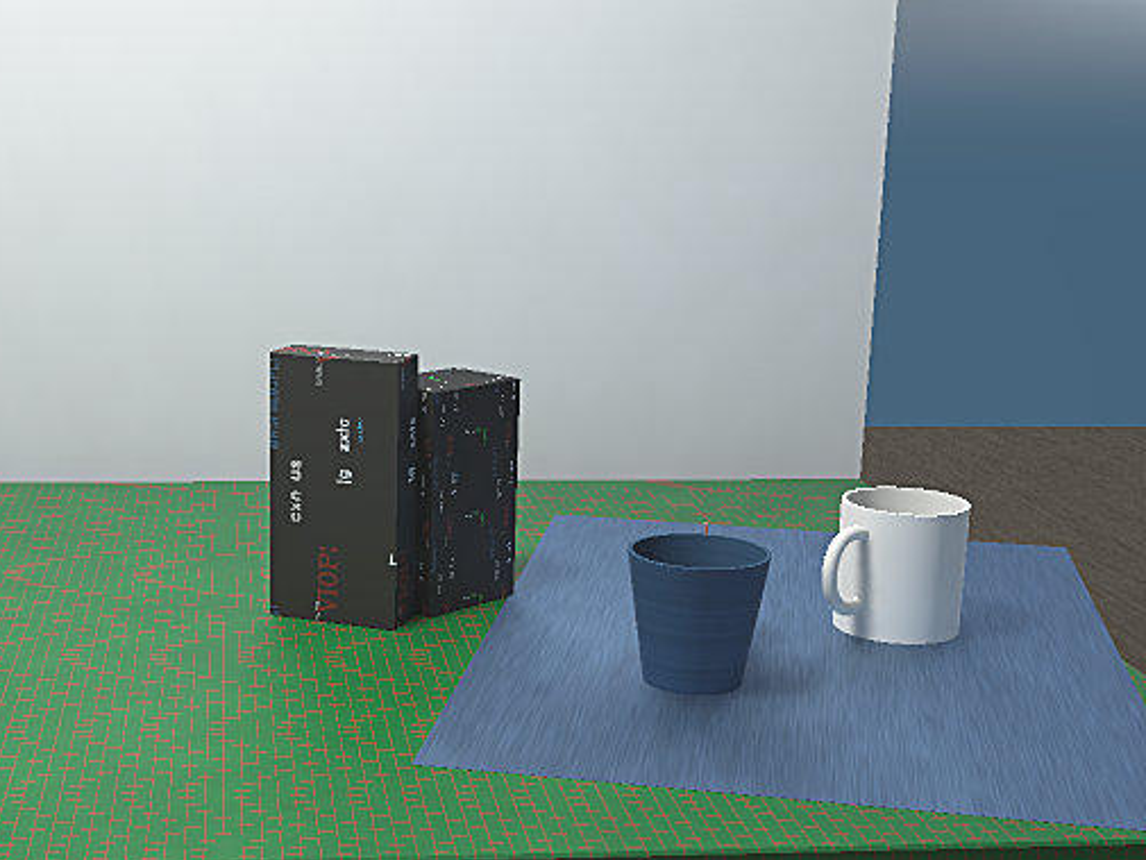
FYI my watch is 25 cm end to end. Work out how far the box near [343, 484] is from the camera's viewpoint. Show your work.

True size ~ 10.1 cm
Opposite edges: (271, 486), (416, 489)
Apparent size = sqrt((416 - 271)**2 + (489 - 486)**2) = 145 px
Focal length ~ 1910 px
Distance = focal length * true size / apparent size = 1910 * 10.1 / 145 = 133.0 cm
